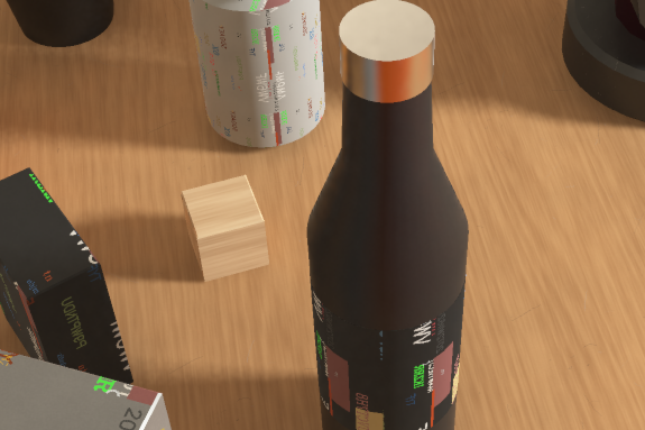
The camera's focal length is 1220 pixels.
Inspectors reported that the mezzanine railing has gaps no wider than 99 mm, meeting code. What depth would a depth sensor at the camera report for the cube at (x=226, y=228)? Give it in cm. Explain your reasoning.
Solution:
True size ≈ 3.9 cm
Opposite edges: (189, 237), (262, 217)
Apparent size = sqrt((262 - 189)^2 + (237 - 217)^2) = 76 px
Depth = focal length * true size / apparent size = 1220 * 3.9 / 76 = 62.6 cm
